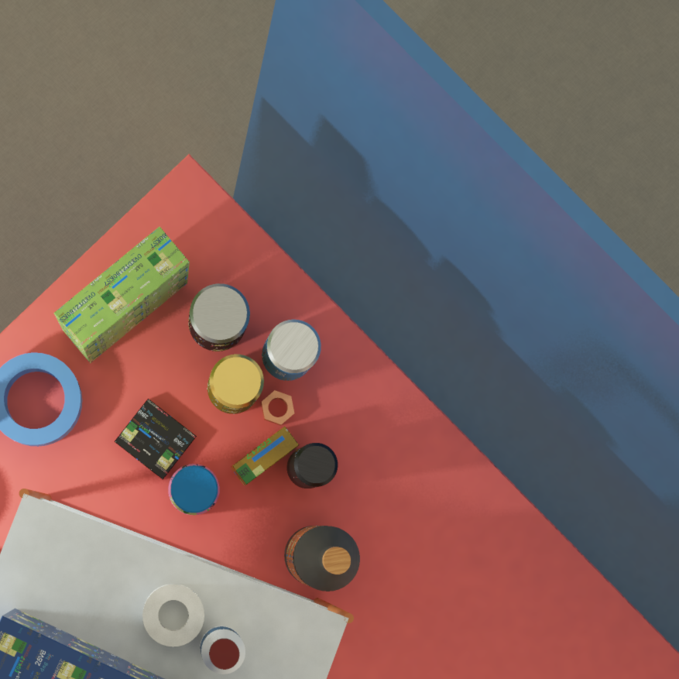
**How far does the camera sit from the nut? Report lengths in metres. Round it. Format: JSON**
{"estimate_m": 2.2}

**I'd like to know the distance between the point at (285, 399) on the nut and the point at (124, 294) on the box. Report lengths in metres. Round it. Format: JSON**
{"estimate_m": 0.3}

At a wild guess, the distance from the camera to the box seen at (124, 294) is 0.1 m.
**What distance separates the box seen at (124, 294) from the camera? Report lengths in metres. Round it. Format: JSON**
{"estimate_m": 2.1}

